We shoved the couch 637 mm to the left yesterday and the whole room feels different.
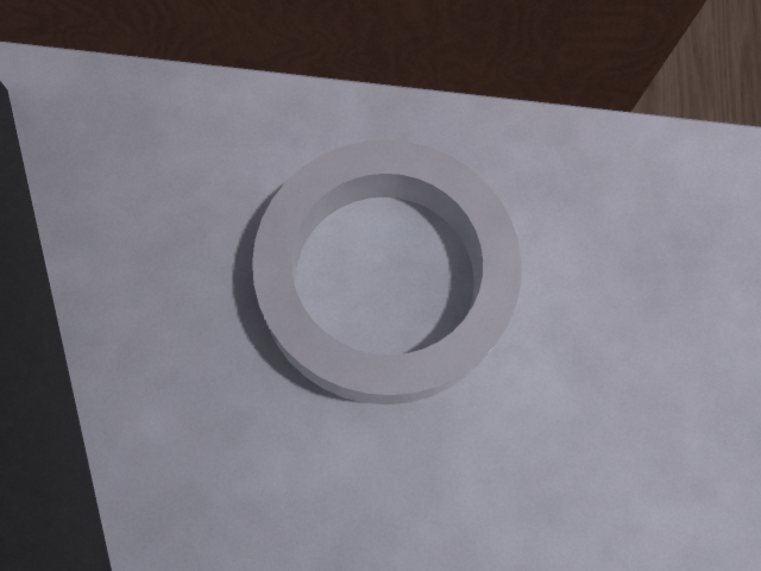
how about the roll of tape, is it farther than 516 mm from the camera no
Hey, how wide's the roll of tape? 107 mm
